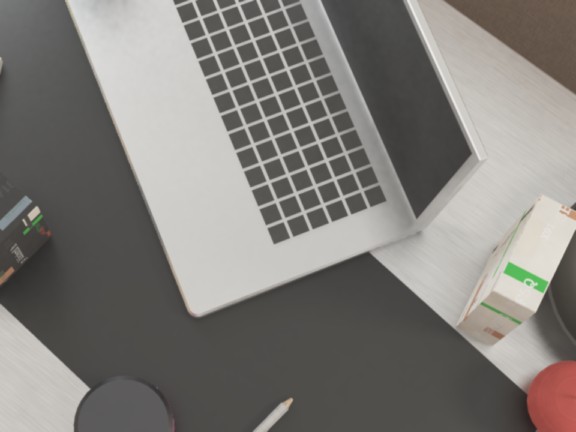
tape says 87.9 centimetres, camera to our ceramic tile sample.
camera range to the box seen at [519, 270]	110.3 centimetres
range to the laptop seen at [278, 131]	128.9 centimetres
